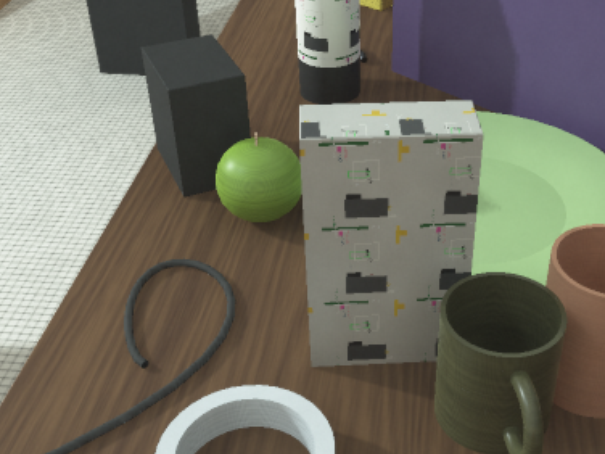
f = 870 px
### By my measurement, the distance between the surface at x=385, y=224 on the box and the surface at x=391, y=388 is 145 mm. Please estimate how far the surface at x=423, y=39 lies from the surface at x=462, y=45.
It comes to 60 mm.

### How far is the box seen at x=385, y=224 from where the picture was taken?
Depth: 625 mm.

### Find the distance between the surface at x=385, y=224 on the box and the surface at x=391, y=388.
I get 145 mm.

